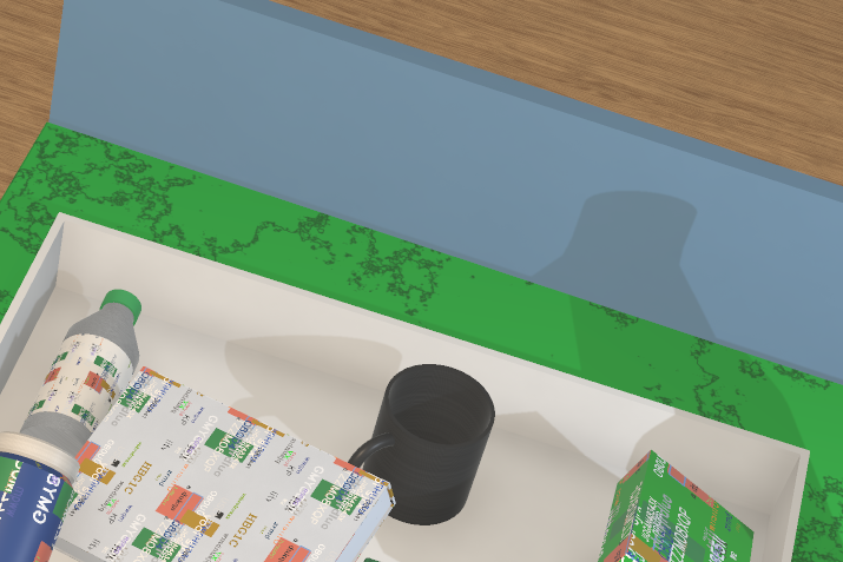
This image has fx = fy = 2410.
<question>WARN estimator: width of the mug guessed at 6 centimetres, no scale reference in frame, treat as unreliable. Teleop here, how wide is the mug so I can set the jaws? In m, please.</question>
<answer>0.08</answer>
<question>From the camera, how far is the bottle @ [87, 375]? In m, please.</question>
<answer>1.77</answer>
